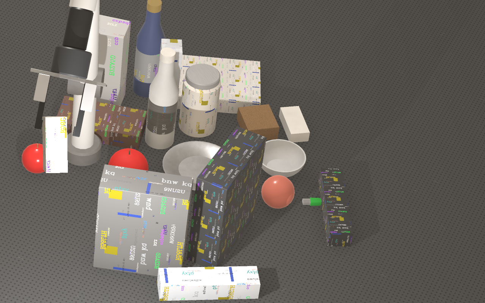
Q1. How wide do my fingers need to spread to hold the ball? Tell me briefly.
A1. Looks like 0.07 m.

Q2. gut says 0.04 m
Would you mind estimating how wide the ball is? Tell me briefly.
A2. Looks like 0.07 m.

